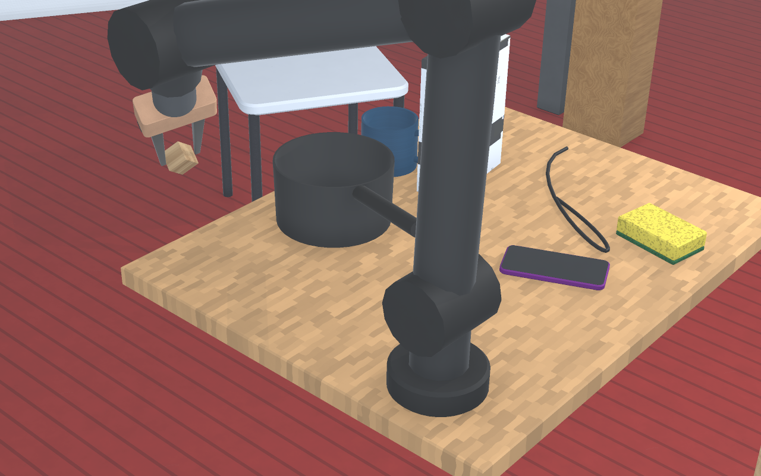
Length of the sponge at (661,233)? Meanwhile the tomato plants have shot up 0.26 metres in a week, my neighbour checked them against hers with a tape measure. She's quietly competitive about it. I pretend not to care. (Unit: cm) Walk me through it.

Depth ≈ 165.8 cm
Opposite edges: (623, 214), (698, 252)
Size in the image = √((698 - 623)² + (252 - 214)²) = 84 px
Focal length ≈ 1200 px
True size = depth × size in the image / focal length = 165.8 × 84 / 1200 = 11.6 cm
